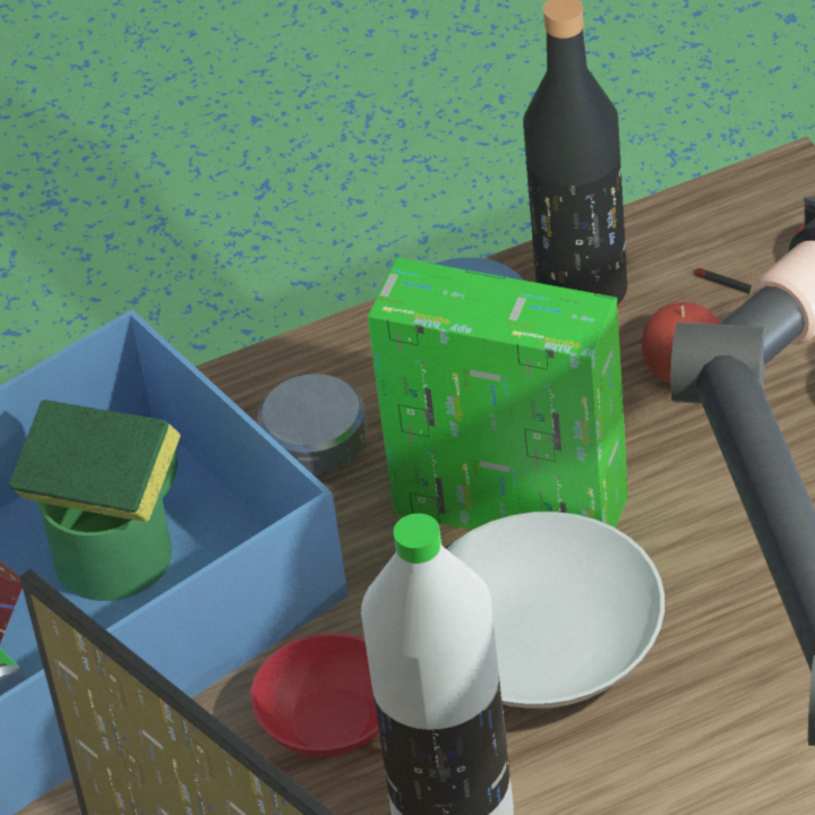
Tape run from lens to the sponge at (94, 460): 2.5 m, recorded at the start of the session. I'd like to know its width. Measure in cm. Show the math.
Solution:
Distance from the camera = 250.0 cm (given)
Edge pixels: (85, 509), (103, 410)
Apparent span = sqrt((103 - 85)^2 + (509 - 410)^2) = 101 px
Focal length ≈ 3390 px
Physical span = distance from the camera * apparent span / focal length = 250.0 * 101 / 3390 = 7.4 cm
